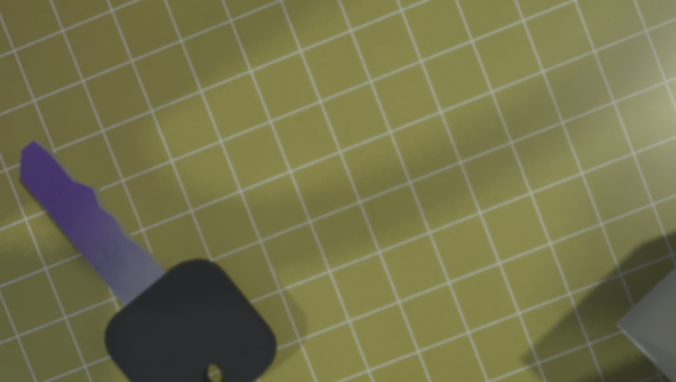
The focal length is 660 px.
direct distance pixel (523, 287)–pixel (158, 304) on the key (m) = 0.056
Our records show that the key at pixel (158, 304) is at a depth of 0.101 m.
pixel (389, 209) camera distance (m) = 0.102
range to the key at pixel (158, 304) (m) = 0.101
